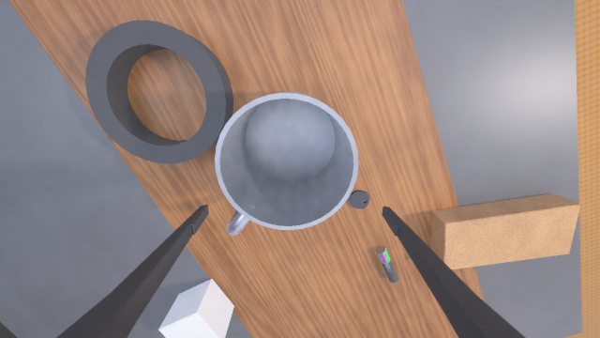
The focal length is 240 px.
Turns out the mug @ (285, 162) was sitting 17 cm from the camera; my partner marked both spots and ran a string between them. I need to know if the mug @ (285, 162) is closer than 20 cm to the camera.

yes

